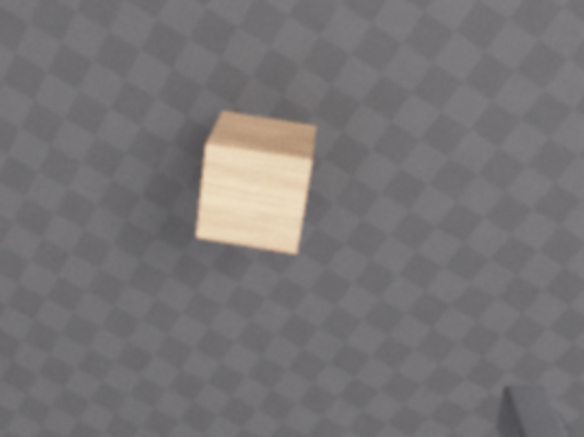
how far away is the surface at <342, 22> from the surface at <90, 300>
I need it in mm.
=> 148 millimetres
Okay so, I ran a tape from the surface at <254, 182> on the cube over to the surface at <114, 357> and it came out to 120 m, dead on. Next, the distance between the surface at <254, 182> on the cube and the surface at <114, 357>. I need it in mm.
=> 120 m can't be right. It looks like about 119 millimetres.
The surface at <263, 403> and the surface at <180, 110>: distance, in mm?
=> 130 millimetres
